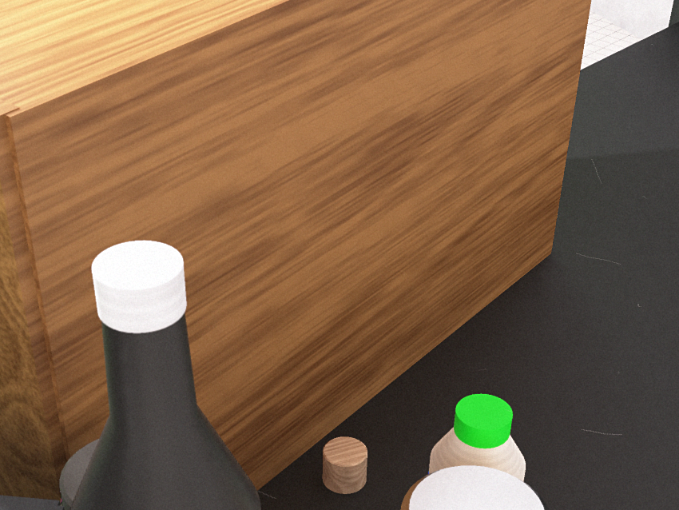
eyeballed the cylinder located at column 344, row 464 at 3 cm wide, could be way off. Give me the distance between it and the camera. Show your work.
Physical size ≈ 2.7 cm
Edge pixels: (323, 465), (366, 465)
Size in the image = 366 − 323 = 43 px
Focal length ≈ 1100 px
Distance from the camera = focal length × physical size ÷ size in the image = 1100 × 2.7 ÷ 43 = 69.1 cm
